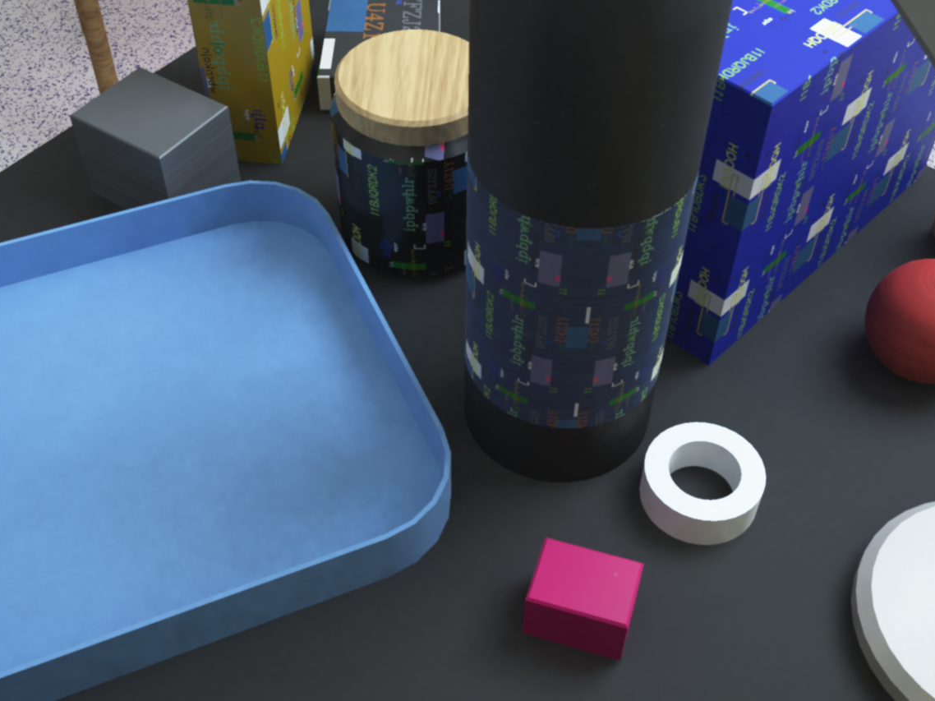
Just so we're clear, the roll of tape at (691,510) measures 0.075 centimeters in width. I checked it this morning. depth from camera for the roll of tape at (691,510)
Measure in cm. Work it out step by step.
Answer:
0.075 centimeters can't be right, so I'll go by the picture.
True size ≈ 5.1 cm
Edge pixels: (644, 464), (758, 502)
Size in the image = √((758 - 644)² + (502 - 464)²) = 120 px
Focal length ≈ 1200 px
Depth = focal length · true size / size in the image = 1200 · 5.1 / 120 = 51.0 cm
